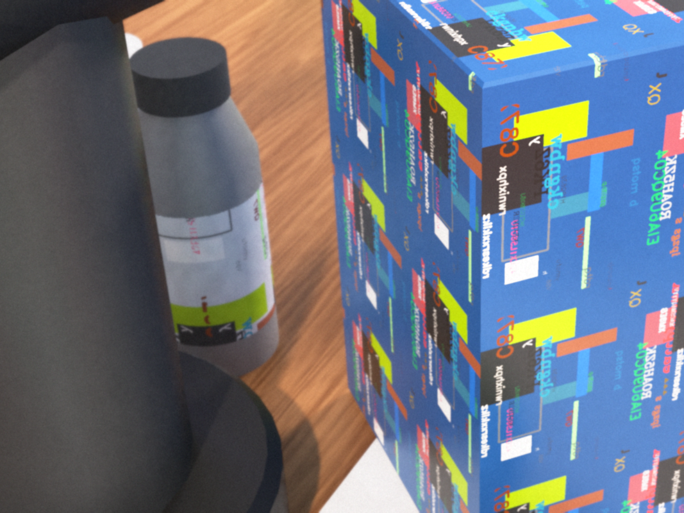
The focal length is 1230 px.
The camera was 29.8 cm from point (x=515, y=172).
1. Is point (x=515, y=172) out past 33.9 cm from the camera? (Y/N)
N
